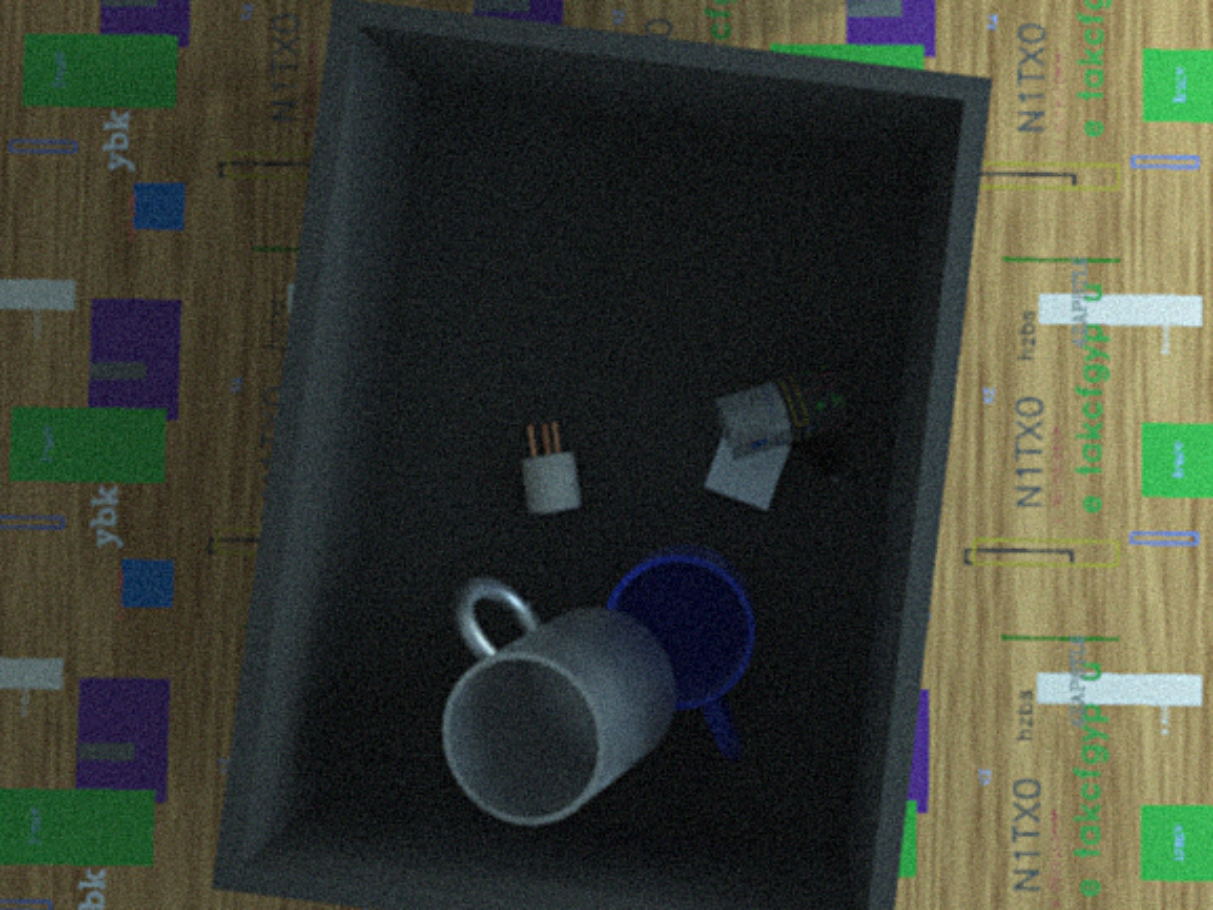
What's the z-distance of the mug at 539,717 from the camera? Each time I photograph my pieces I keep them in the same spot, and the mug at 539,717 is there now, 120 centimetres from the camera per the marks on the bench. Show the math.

Depth ≈ 120.0 cm (given)
Answer: 120.0 cm
